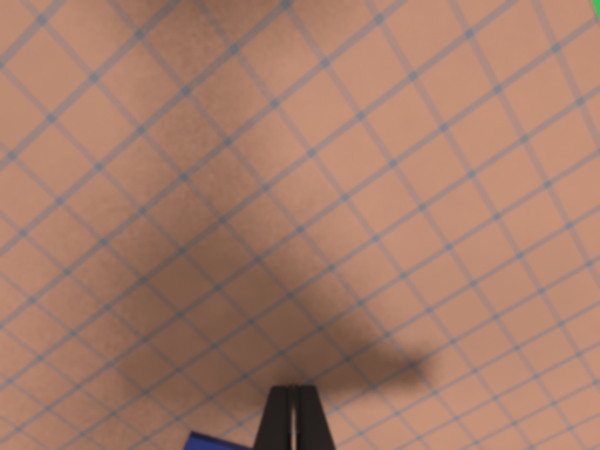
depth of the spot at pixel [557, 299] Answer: 124 millimeters
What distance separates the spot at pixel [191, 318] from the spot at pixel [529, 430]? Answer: 135 millimeters
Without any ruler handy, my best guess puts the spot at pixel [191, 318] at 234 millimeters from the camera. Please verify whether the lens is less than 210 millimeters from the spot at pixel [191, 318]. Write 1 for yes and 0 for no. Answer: 1
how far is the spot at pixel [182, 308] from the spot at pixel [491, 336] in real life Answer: 104 millimeters
